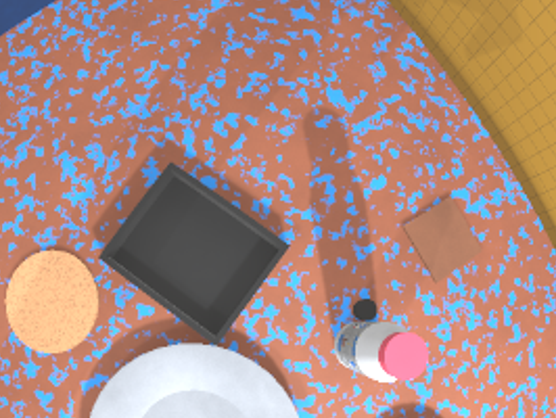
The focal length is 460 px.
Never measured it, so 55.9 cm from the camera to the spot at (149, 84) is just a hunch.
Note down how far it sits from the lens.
42.8 cm
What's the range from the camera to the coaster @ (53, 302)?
36.7 cm
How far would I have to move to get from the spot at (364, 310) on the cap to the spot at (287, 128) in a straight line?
18 cm
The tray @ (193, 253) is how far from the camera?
38.9 cm
